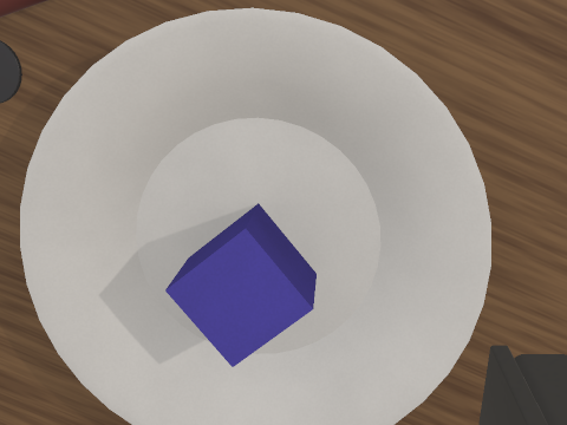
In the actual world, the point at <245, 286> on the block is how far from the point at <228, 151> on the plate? 4.5cm
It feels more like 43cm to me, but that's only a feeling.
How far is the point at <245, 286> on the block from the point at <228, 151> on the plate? 4.5cm
